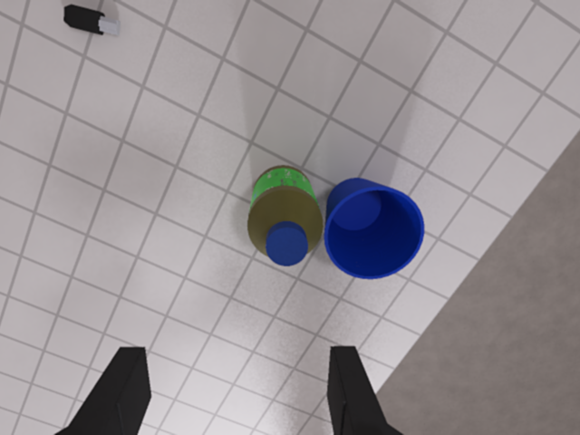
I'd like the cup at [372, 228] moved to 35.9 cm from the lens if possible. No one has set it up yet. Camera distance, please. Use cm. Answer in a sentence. The camera is separated from the cup at [372, 228] by 39.2 cm.
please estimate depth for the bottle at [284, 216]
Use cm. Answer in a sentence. Seen from the camera, the bottle at [284, 216] lies at a depth of 27.5 cm.
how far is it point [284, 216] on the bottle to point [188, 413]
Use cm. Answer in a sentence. The vector from point [284, 216] on the bottle to point [188, 413] has a length of 35.5 cm.
